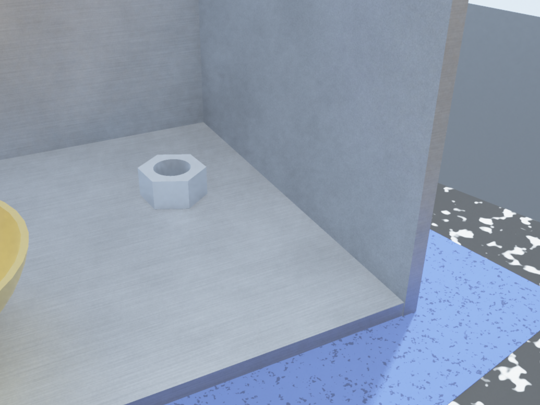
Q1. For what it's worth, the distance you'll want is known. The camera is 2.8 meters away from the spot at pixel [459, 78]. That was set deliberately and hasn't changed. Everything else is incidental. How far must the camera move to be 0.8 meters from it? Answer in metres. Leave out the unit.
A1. 2

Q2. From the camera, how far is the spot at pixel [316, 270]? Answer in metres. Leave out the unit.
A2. 0.25

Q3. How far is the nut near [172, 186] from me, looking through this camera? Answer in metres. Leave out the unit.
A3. 0.28

